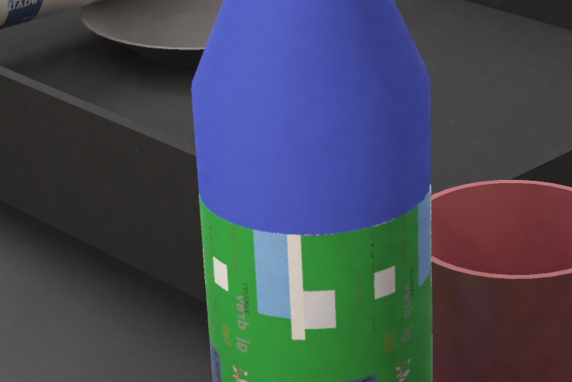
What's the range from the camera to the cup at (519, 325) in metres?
0.649 meters from the camera.
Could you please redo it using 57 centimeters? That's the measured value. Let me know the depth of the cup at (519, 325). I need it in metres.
0.57 meters from the camera.
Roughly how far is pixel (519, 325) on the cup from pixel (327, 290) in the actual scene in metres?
I get 0.115 meters.
